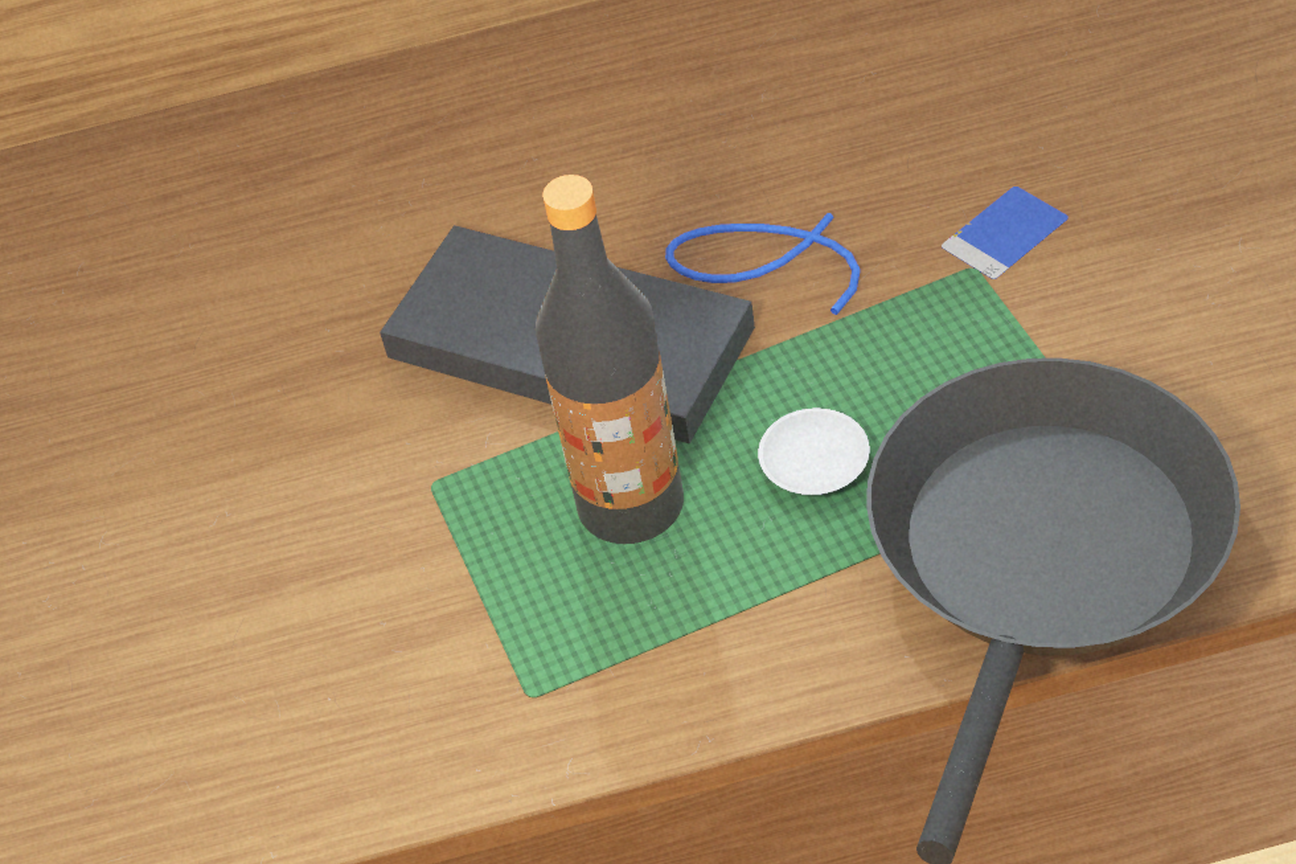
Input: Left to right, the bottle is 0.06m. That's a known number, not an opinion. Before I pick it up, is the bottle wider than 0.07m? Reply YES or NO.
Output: NO.
